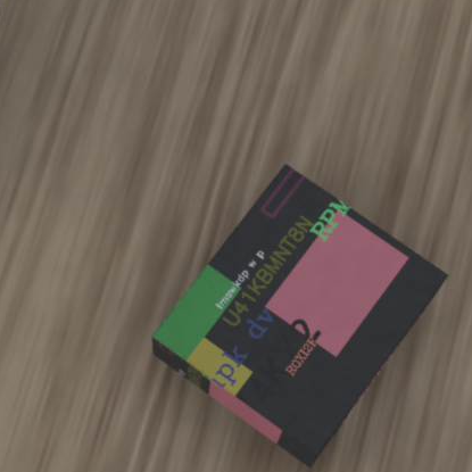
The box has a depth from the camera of 46.1 centimetres.
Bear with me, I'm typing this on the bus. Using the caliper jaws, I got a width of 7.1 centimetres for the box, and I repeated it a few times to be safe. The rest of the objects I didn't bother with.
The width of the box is 7.1 centimetres.
